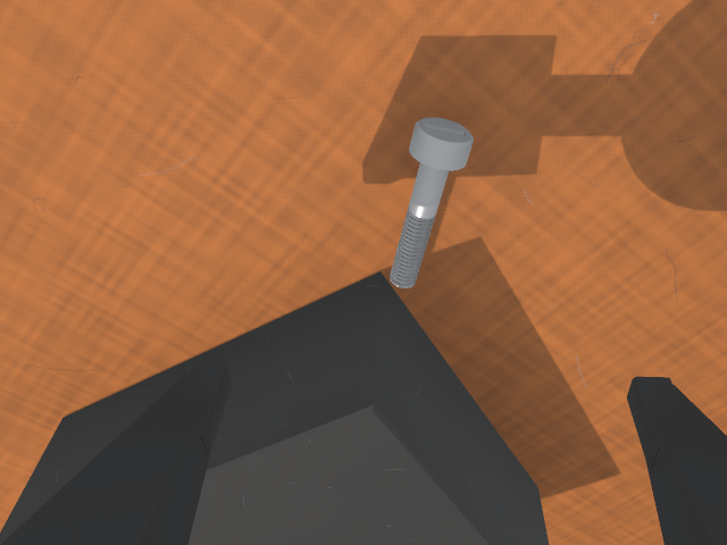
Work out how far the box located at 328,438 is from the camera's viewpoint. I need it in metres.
0.163 m

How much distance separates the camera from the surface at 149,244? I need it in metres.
0.199 m

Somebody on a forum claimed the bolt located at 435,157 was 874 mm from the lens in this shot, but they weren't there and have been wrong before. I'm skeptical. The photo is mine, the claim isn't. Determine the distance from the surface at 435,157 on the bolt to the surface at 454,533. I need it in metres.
0.105 m

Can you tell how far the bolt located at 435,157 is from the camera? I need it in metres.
0.16 m

